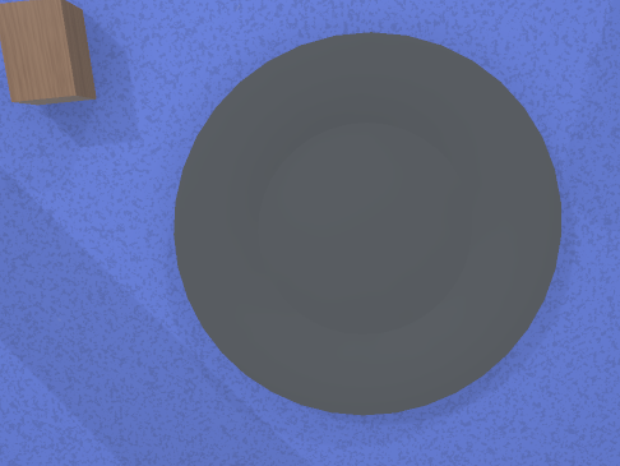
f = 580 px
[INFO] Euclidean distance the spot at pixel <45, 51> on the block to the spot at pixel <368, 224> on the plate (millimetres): 193
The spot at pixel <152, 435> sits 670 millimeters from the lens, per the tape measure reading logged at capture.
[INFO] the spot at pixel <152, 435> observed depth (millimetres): 670
